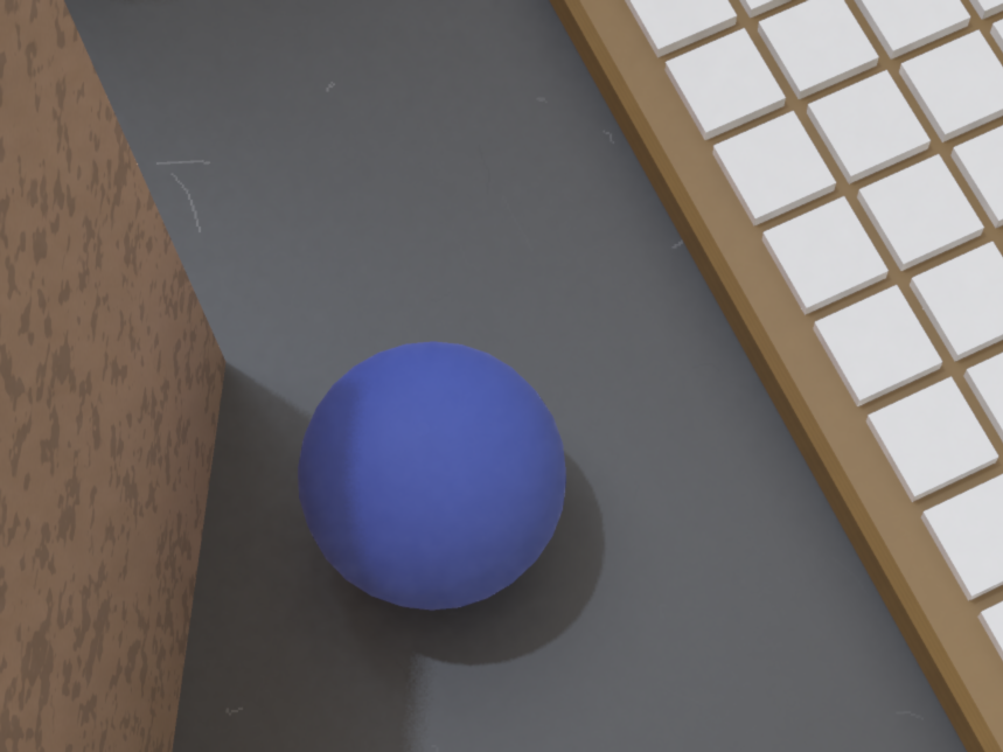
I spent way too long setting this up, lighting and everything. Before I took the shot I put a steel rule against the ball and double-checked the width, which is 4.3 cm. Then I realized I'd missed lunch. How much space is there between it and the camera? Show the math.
Physical size = 4.3 cm (from the question)
Edges: (305, 518), (559, 433)
Size in pixels = sqrt((559 - 305)^2 + (518 - 433)^2) = 268 px
Focal length: about 2000 px
Depth = focal length * physical size / size in pixels = 2000 * 4.3 / 268 = 32.1 cm
